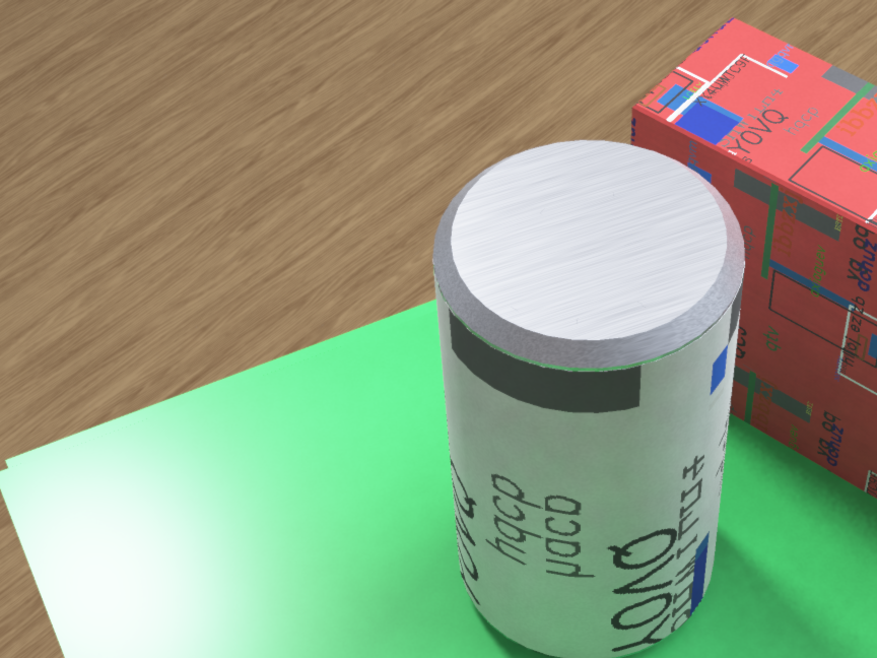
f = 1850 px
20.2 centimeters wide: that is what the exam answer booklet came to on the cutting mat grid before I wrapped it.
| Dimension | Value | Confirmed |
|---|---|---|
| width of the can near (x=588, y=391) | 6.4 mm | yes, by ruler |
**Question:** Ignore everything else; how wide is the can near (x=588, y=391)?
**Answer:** It looks closer to 6.4 centimeters, so I'd double-check that 6.4 mm.

